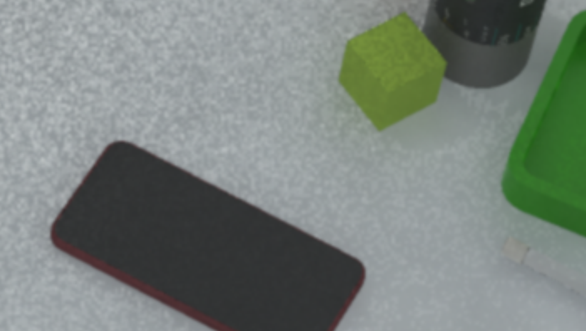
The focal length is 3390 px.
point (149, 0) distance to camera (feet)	6
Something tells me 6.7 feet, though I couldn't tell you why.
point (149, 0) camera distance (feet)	6
